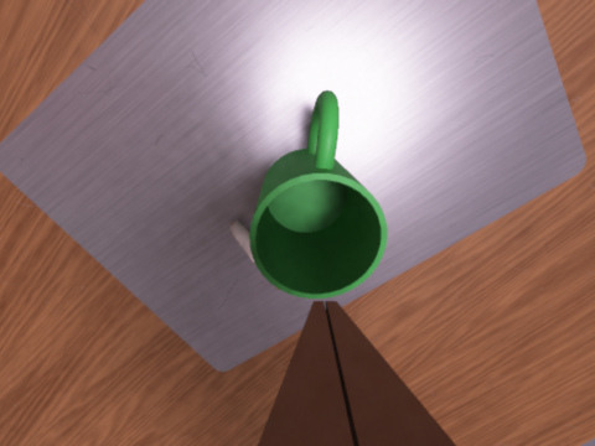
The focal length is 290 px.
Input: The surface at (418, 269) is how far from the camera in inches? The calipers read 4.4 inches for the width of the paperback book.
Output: 9.9 inches
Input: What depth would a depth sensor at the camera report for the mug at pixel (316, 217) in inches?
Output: 8.9 inches
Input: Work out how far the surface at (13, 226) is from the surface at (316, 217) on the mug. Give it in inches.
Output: 9.6 inches
